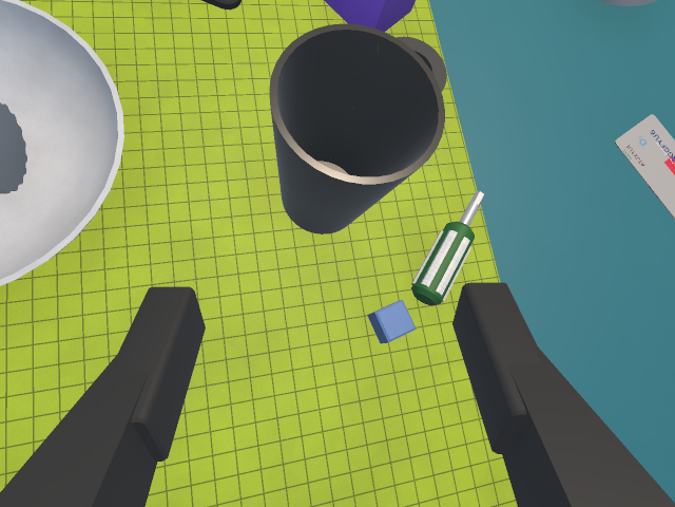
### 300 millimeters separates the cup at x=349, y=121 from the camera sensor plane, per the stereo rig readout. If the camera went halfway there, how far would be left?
150 millimeters.

